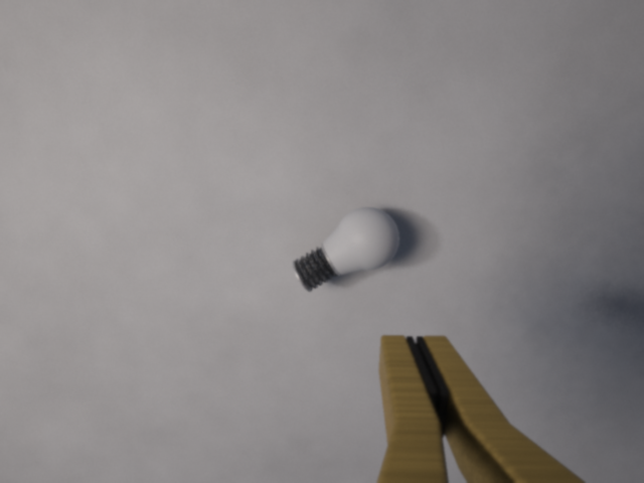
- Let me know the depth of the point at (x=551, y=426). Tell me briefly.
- The depth of the point at (x=551, y=426) is 8.4 inches.
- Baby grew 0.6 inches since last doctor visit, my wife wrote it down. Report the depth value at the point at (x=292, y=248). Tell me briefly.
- The depth of the point at (x=292, y=248) is 7.2 inches.
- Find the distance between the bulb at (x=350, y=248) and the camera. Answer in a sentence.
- The camera sees the bulb at (x=350, y=248) at a depth of 6.1 inches.
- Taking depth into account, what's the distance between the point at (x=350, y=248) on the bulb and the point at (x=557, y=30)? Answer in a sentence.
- Going straight from the point at (x=350, y=248) on the bulb to the point at (x=557, y=30) covers 5 inches.
